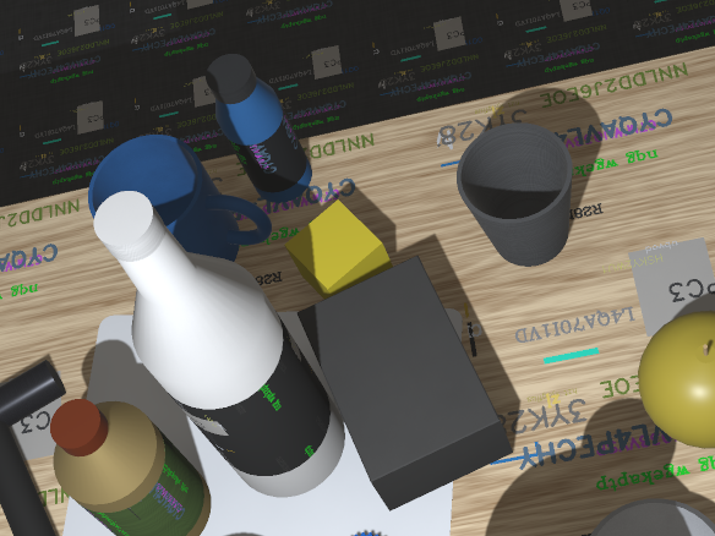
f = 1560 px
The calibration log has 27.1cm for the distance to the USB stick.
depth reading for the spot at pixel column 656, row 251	100.7cm
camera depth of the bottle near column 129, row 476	89.3cm
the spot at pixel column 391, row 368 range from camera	94.9cm
